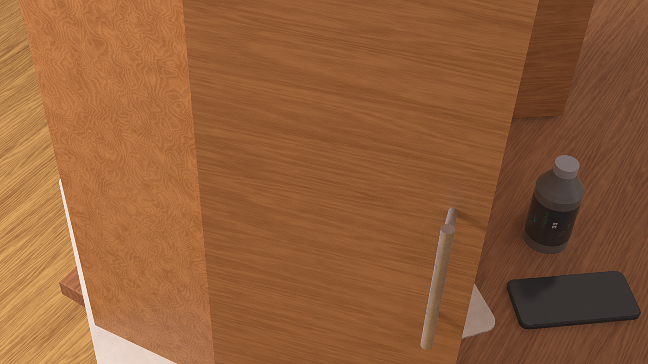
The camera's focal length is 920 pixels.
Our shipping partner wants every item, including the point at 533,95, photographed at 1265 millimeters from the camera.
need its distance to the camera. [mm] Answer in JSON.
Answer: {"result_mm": 1369}
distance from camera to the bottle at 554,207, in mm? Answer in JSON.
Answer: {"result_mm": 1150}
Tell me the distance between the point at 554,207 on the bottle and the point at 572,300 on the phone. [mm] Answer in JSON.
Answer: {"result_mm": 117}
